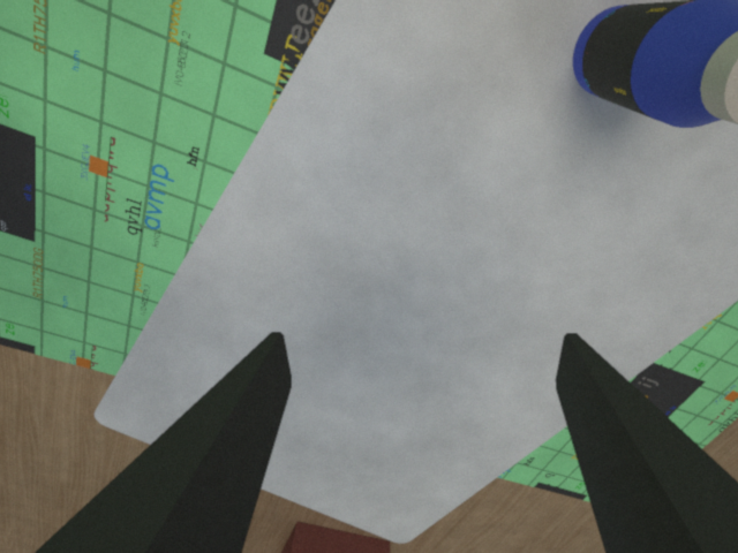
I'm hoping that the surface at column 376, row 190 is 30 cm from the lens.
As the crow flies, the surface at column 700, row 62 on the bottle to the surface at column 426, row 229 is 17.3 cm.
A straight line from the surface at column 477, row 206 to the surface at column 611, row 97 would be 10 cm long.
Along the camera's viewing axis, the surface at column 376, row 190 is 27.8 cm out.
